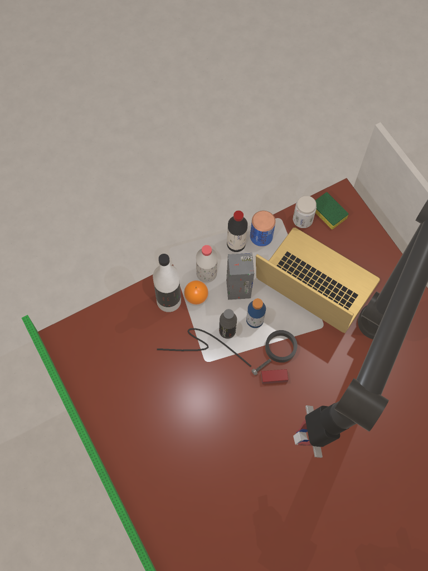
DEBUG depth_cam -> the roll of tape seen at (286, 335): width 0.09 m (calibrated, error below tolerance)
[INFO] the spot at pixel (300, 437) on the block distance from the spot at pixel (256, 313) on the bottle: 0.44 m.
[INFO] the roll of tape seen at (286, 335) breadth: 0.09 m.
